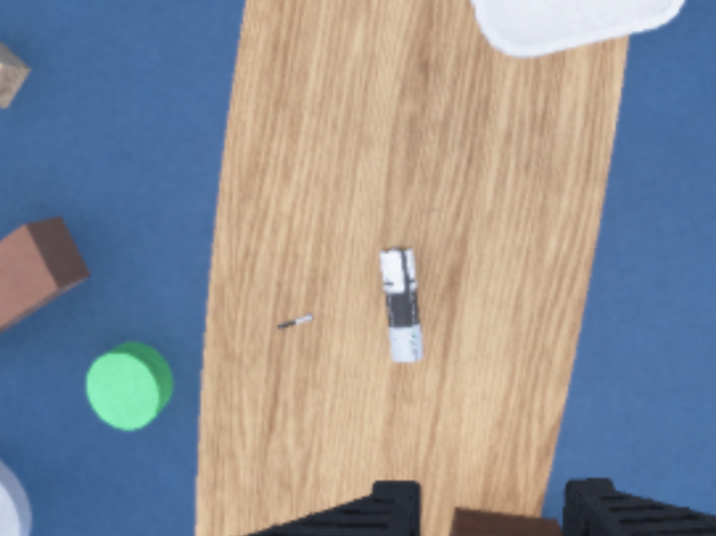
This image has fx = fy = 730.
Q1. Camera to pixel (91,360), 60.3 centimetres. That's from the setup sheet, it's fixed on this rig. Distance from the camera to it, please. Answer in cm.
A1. 60.3

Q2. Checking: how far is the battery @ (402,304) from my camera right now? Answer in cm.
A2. 53.9

